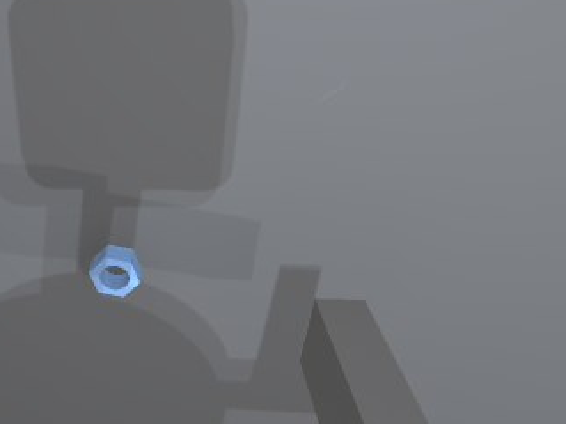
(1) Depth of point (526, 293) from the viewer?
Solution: About 174 millimeters.
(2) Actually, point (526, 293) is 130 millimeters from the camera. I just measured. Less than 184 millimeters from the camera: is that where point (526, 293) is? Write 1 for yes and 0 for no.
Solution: 1
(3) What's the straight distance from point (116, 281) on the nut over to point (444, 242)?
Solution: About 68 millimeters.
